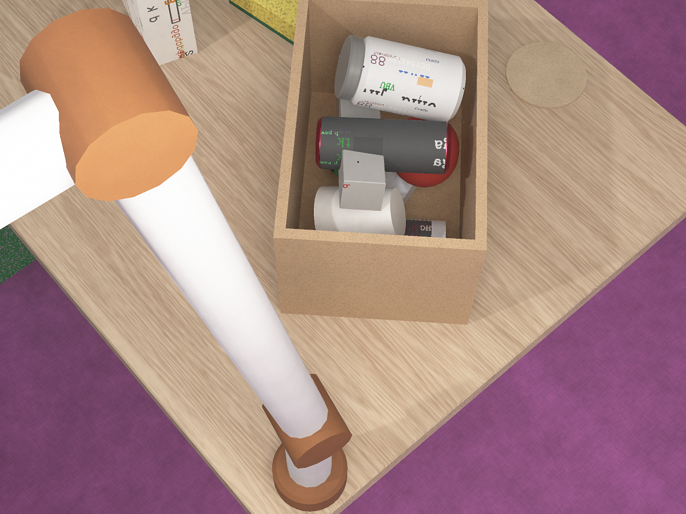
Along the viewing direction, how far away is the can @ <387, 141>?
~43.4 inches
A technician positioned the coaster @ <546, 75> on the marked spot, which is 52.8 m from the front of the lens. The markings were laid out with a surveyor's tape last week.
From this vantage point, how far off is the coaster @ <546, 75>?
I think there's been a mix-up: it looks like 52.8 inches, not 52.8 m.
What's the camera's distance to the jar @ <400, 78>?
~43.6 inches
